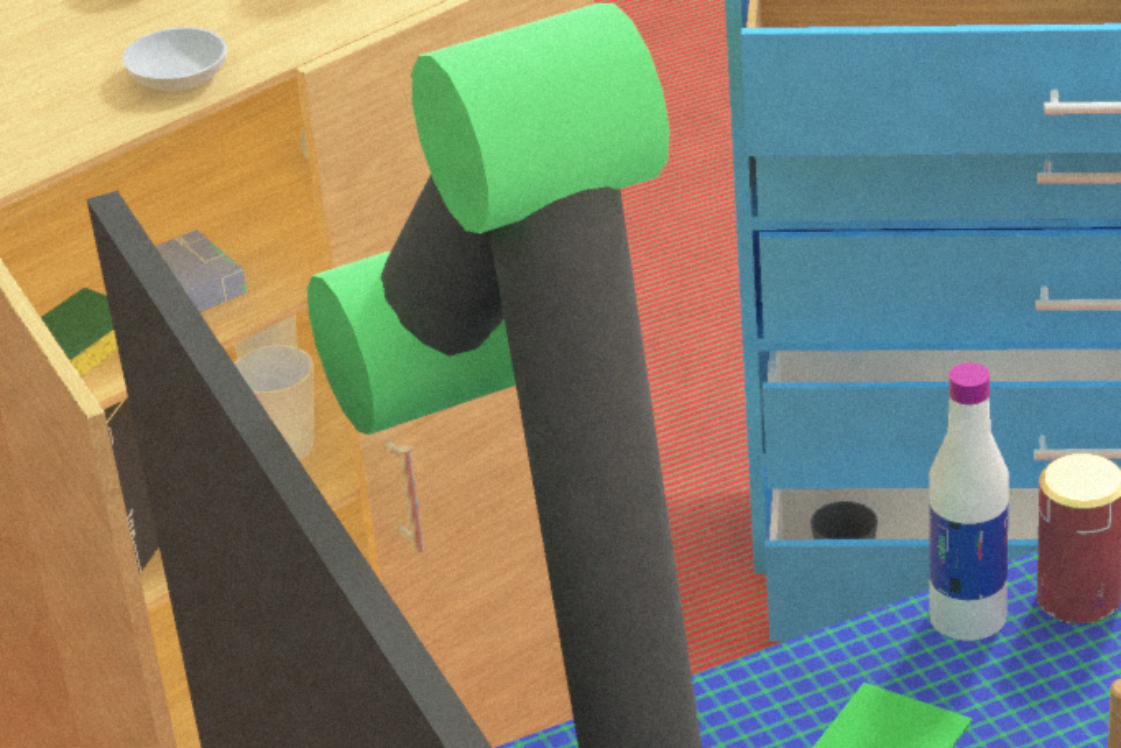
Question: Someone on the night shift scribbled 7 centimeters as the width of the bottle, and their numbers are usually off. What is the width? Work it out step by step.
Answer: Distance ≈ 230.5 cm
Edge pixels: (929, 501), (1008, 501)
Apparent span = 1008 − 929 = 79 px
Focal length ≈ 3060 px
Real span = distance × apparent span / focal length = 230.5 × 79 / 3060 = 6.0 cm
